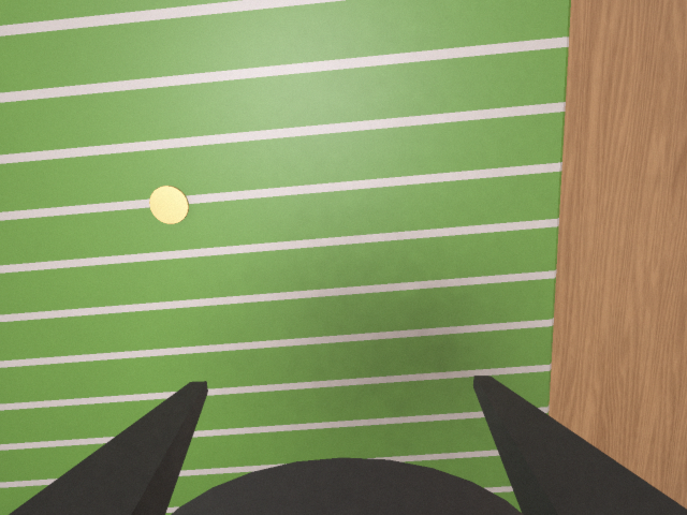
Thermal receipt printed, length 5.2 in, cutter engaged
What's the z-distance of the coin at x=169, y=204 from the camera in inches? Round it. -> ~10 in
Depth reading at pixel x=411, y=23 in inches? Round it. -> ~9 in
